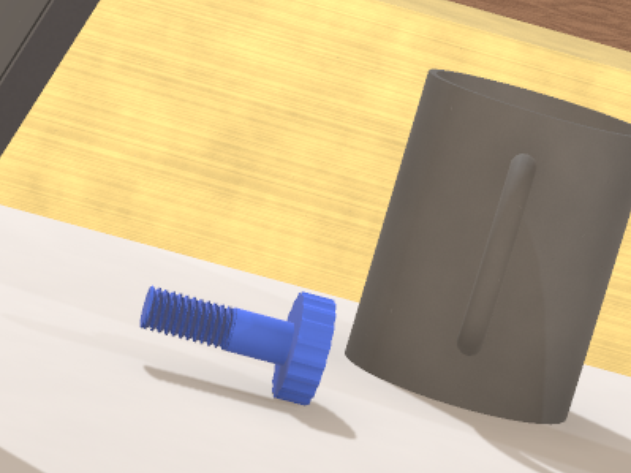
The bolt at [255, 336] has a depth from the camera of 115.9 centimeters.
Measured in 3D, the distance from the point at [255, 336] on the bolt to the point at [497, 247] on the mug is 10.3 centimeters.
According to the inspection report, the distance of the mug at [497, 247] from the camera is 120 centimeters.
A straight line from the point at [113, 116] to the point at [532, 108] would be 230.5 centimeters long.
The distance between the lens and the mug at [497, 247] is 120 centimeters.
